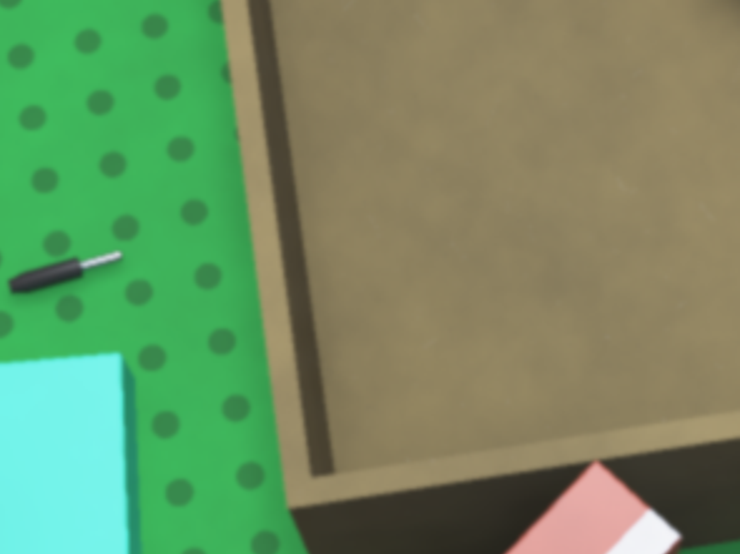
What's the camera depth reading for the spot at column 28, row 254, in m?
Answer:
1.083 meters.
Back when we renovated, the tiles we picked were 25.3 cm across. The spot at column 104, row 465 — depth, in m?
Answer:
1.013 meters.
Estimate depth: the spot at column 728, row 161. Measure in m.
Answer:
1.071 meters.
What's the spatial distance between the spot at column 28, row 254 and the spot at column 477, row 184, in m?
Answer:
0.193 meters.
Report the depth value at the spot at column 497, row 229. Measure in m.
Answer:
1.068 meters.
